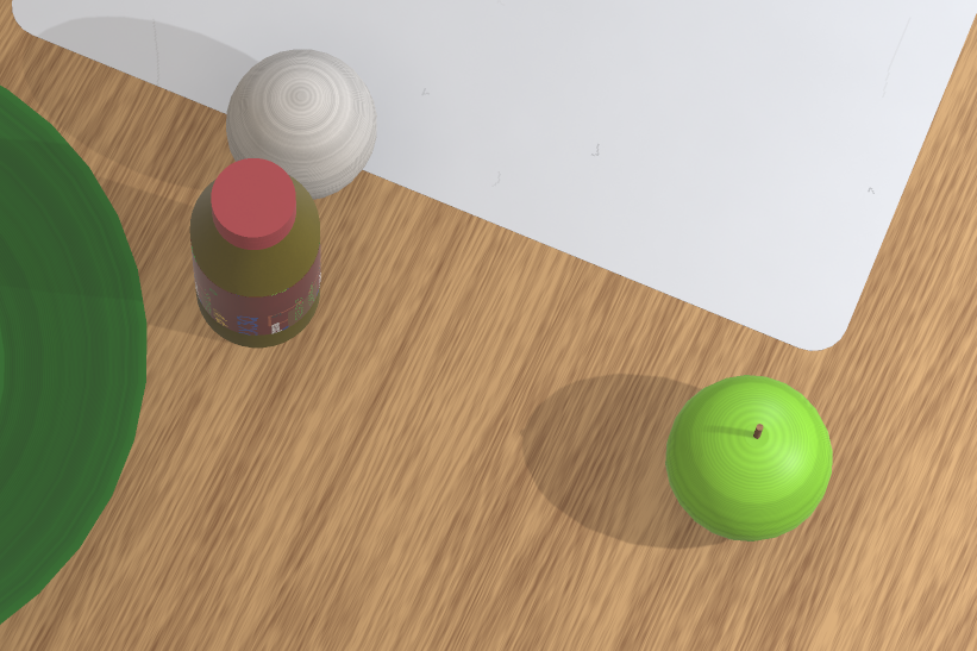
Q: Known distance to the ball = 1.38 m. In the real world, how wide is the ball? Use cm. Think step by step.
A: Depth ≈ 138.0 cm, as given
Opposite edges: (238, 85), (371, 151)
Size in pixels = √((371 - 238)² + (151 - 85)²) = 148 px
Focal length ≈ 3790 px
Physical size = depth · size in pixels / focal length = 138.0 · 148 / 3790 = 5.4 cm
